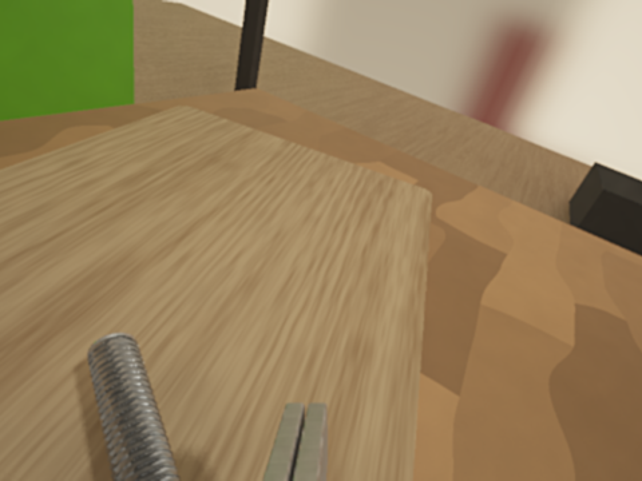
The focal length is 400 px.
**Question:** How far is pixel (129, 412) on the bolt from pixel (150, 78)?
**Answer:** 289.1cm

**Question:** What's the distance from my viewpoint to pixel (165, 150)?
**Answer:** 32.4cm

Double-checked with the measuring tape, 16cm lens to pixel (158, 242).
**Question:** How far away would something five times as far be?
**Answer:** 80cm

